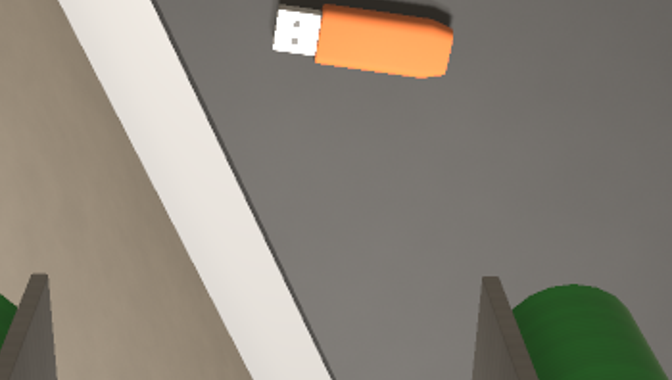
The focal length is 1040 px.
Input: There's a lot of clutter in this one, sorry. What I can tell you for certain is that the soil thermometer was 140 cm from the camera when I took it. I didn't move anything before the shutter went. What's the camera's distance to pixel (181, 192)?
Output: 133.7 cm
